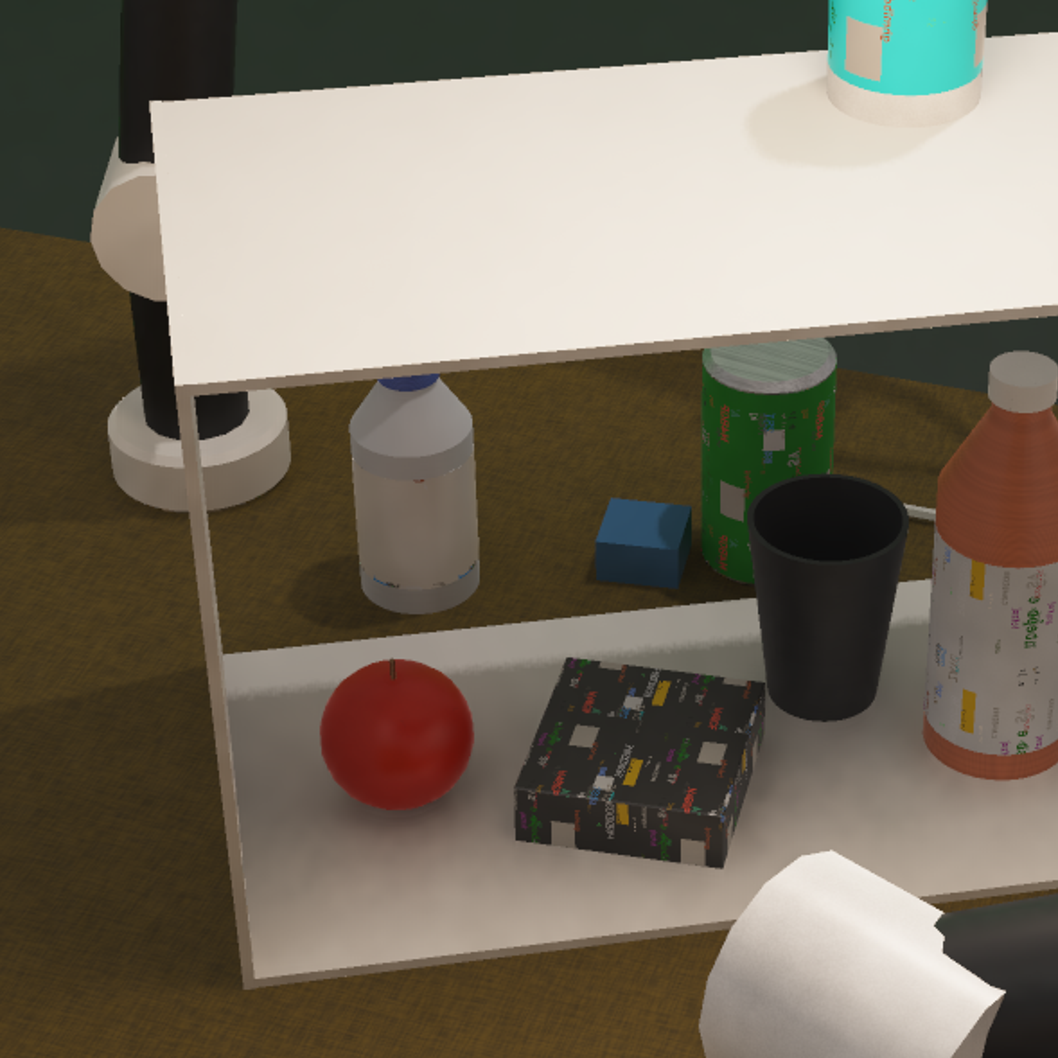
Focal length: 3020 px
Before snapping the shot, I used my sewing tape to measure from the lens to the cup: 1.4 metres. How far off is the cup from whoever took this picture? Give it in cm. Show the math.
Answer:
Distance = 140.0 cm (your figure)
There's nothing to calculate: the depth is 140.0 cm.
